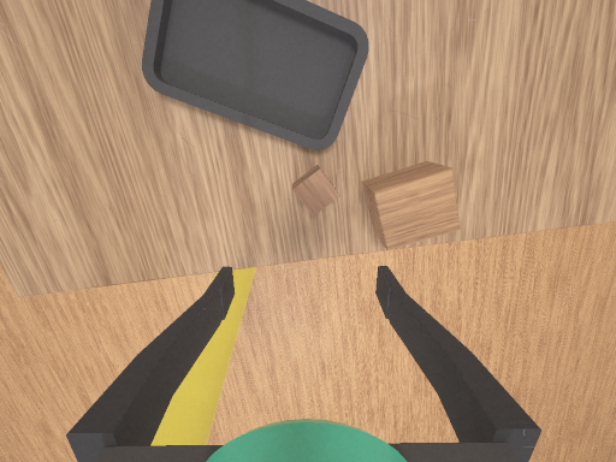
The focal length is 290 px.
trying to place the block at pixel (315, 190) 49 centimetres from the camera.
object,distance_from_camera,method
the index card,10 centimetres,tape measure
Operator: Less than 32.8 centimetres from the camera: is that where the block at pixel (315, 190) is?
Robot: yes
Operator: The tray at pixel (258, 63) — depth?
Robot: Roughly 20.4 centimetres.
